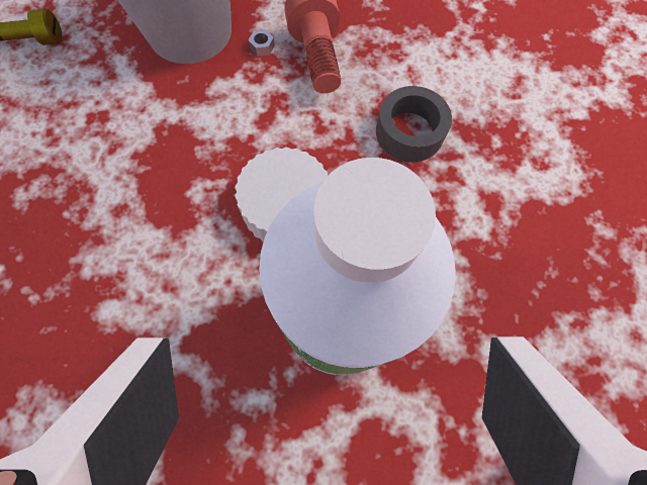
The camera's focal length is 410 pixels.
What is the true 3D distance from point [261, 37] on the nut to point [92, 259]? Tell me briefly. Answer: About 19.7 centimeters.
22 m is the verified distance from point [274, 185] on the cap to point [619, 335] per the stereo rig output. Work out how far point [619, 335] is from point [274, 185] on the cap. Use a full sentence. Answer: It looks closer to 22.2 centimeters, so I'd double-check that 22 m.
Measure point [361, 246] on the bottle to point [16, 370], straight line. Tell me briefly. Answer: I get 23.6 centimeters.
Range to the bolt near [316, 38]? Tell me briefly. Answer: I'd estimate 27.9 centimeters.
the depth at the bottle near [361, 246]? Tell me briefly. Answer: Depth: 9.9 centimeters.
